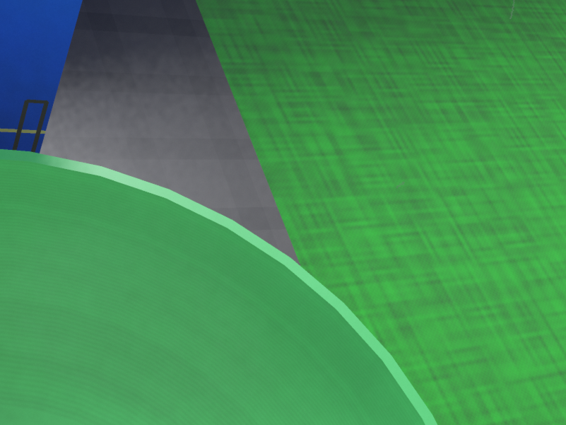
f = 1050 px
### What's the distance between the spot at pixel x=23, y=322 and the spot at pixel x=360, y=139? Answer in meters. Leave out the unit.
0.147

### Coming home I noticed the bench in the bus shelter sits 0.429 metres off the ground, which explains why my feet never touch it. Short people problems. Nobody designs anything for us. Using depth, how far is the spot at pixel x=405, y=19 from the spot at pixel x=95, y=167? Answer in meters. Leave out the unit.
0.201

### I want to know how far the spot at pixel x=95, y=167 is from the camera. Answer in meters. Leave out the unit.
0.237

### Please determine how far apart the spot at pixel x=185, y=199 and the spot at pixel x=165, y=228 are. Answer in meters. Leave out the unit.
0.008

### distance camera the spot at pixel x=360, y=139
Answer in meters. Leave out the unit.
0.349

